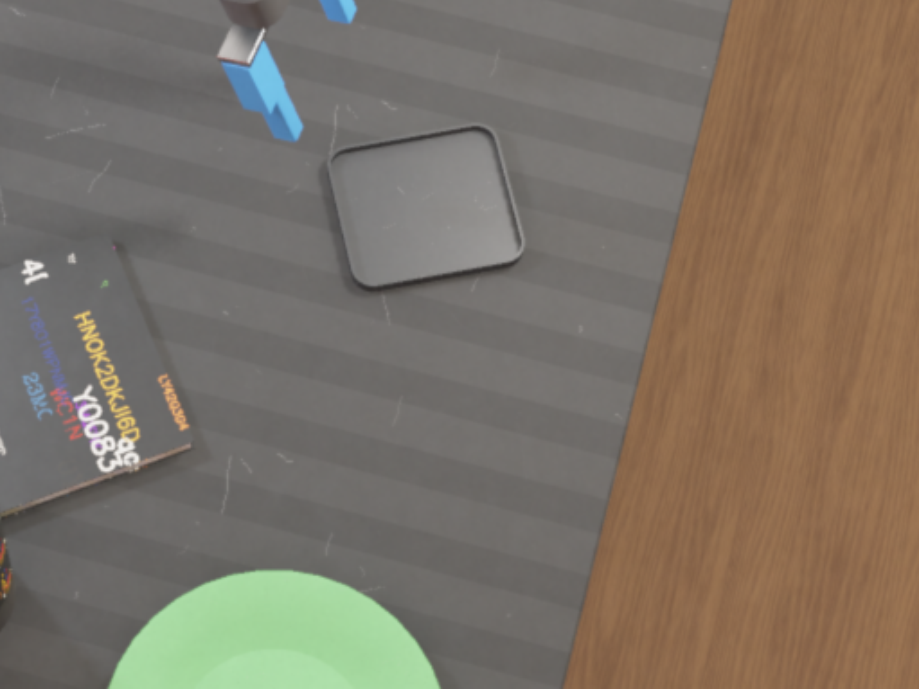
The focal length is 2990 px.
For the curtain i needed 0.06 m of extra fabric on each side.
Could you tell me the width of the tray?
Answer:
0.12 m
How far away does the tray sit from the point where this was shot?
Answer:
2.06 m
